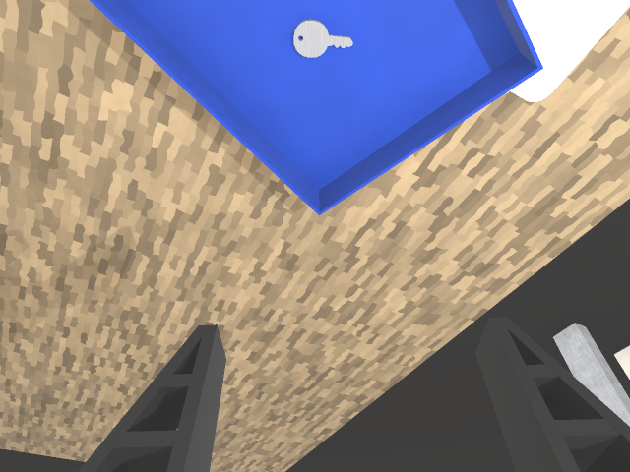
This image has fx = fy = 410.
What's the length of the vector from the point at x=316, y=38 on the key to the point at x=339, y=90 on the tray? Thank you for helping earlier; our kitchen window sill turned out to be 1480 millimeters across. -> Approx. 48 millimeters.
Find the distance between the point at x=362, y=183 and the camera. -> Approx. 383 millimeters.
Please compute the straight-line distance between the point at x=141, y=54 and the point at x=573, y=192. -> Approx. 445 millimeters.
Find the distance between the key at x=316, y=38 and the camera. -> Approx. 330 millimeters.
